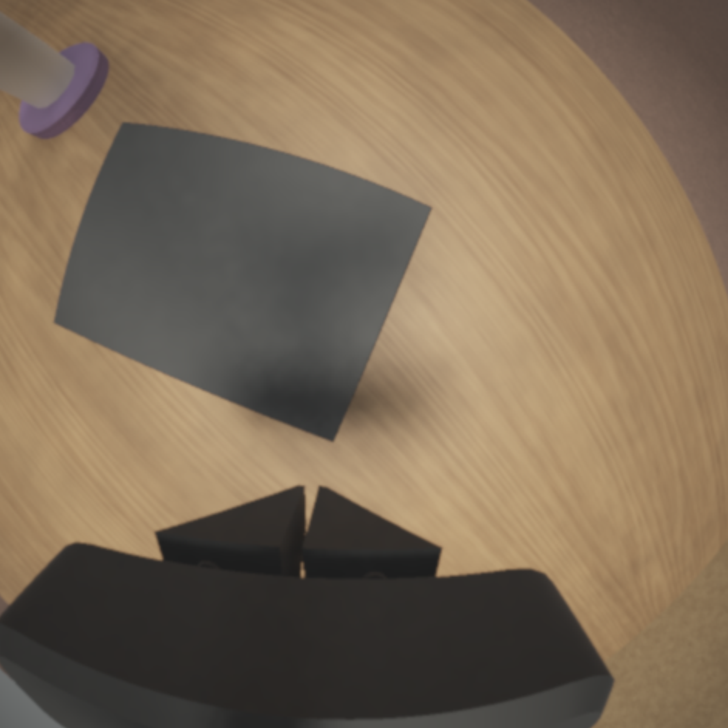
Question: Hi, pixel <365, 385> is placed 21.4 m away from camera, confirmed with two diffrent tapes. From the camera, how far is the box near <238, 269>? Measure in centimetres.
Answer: ~15.3 cm

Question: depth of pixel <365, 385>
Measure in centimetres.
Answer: Roughly 21.4 cm. The 21.4 m figure must have the wrong number or unit.

